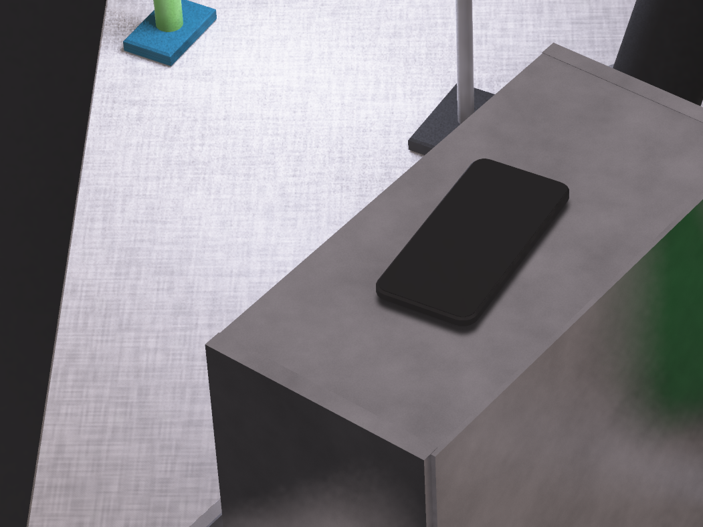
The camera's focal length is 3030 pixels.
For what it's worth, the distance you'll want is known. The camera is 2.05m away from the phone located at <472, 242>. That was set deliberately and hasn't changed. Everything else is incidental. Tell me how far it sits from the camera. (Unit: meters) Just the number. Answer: 2.05
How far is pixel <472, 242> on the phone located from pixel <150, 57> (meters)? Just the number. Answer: 0.86
